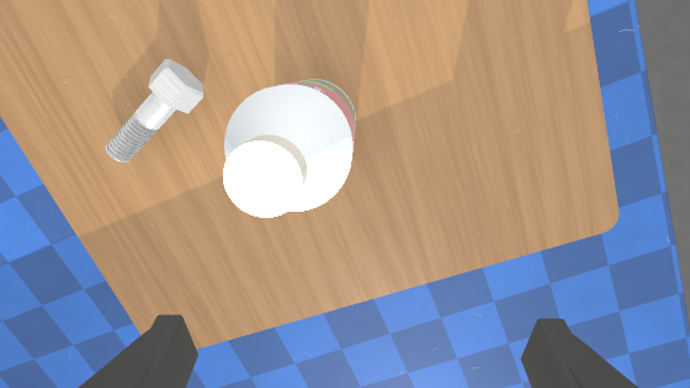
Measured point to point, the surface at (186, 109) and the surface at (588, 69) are 295 millimeters apart.
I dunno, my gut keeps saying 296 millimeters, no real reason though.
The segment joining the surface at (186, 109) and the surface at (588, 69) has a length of 295 millimeters.
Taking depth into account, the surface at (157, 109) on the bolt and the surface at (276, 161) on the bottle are 179 millimeters apart.
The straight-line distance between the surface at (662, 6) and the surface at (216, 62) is 1160 millimeters.
